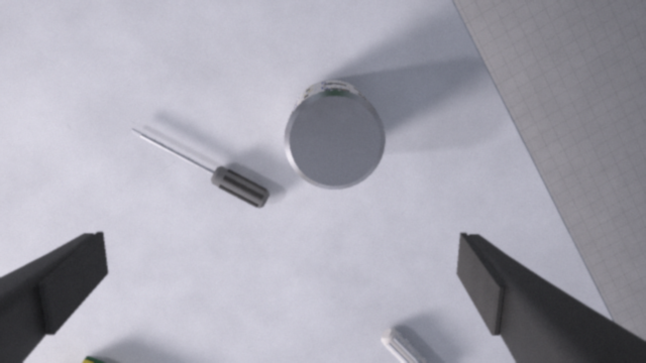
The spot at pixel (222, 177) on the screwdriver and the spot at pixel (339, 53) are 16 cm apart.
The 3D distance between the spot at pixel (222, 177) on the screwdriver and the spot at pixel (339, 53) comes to 16 cm.
